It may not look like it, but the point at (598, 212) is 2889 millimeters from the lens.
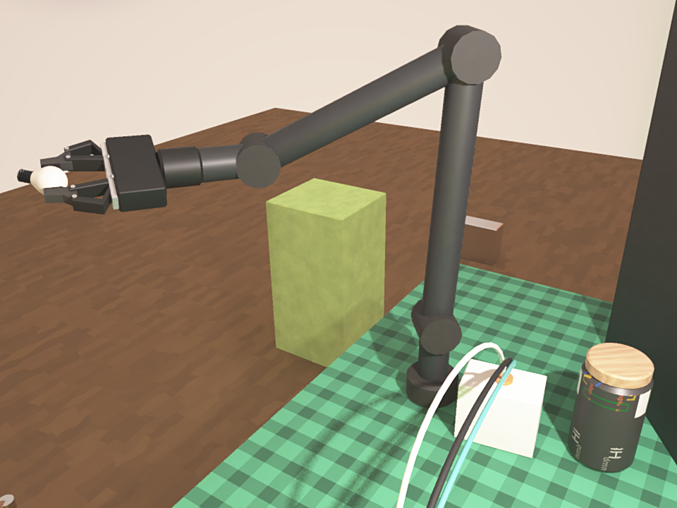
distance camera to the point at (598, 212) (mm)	2889
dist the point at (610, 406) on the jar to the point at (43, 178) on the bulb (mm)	478
